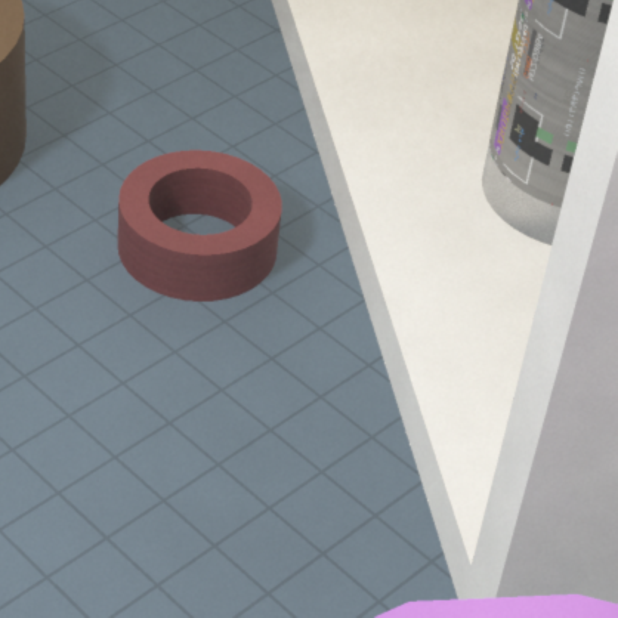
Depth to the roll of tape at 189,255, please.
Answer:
about 51.2cm
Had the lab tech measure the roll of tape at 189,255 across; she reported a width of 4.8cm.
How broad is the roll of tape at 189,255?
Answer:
4.8cm
